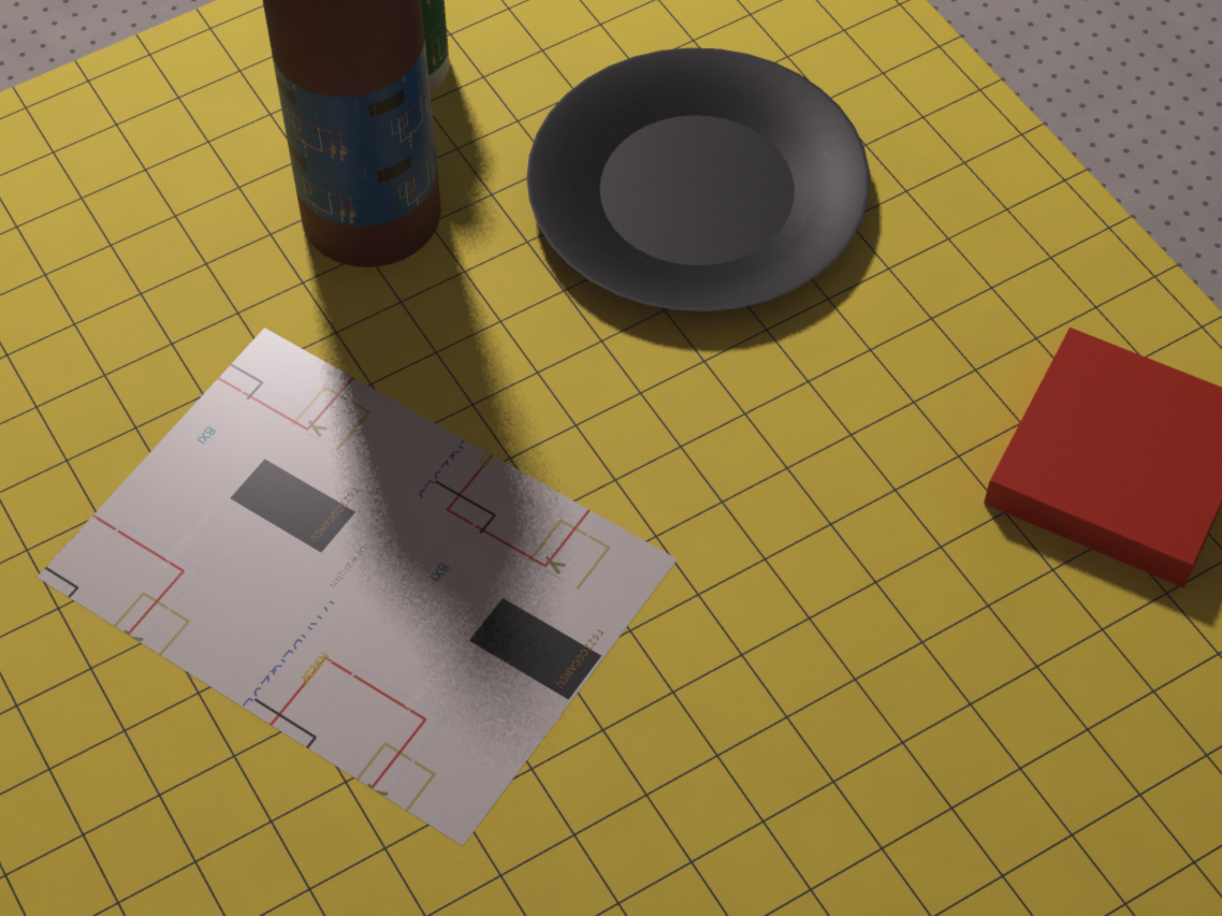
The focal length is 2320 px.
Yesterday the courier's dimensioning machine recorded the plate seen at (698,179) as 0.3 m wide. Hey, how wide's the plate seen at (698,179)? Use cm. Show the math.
Real span = 30.0 cm (from the question)
Answer: 30.0 cm
